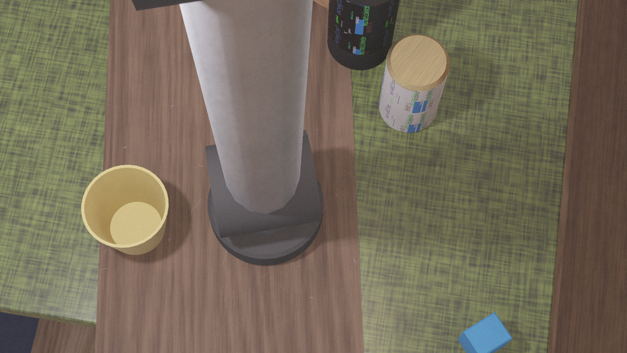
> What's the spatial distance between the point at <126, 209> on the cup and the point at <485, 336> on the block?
Estimated: 409 mm.
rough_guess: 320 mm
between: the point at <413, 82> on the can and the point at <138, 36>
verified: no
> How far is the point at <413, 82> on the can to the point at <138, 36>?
349 mm
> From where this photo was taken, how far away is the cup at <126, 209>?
That's 1115 mm.
